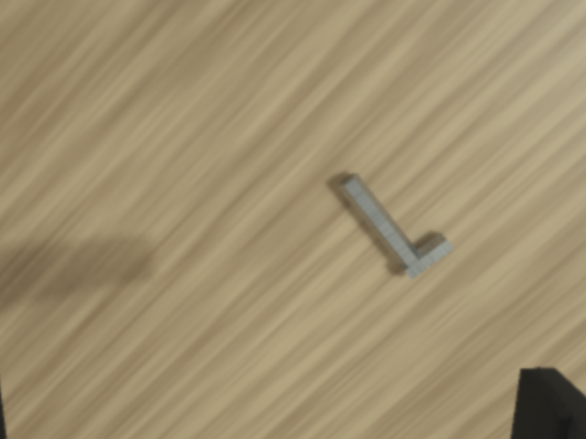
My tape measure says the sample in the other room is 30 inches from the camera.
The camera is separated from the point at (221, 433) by 9 inches.
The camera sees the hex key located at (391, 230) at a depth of 8.1 inches.
